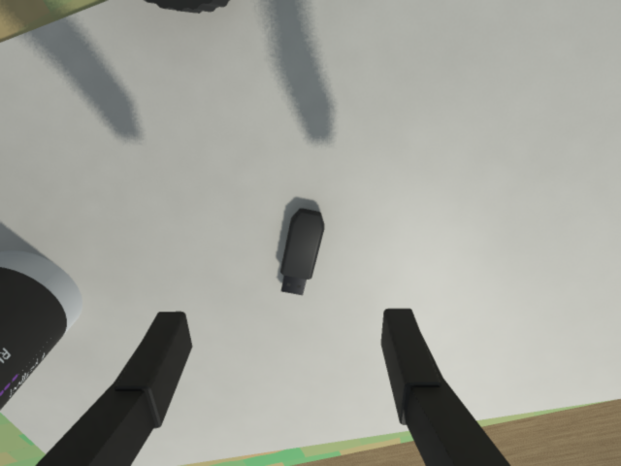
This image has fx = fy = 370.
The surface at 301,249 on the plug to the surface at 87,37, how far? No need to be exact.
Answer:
About 5 inches
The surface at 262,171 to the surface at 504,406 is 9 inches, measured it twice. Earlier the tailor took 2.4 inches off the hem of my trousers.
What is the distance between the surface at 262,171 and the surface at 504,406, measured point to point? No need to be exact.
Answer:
9 inches
